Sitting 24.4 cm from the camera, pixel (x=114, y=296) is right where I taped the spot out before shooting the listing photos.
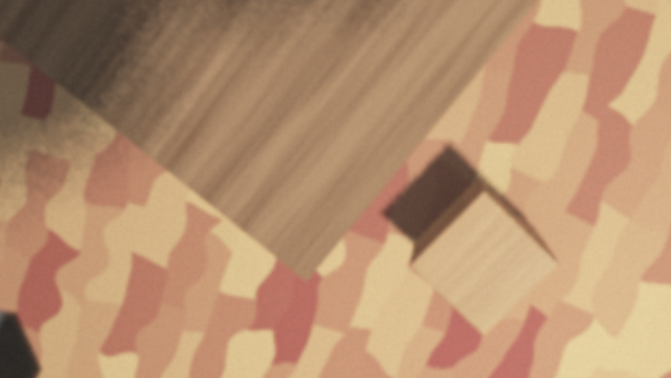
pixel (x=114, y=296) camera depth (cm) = 24.4
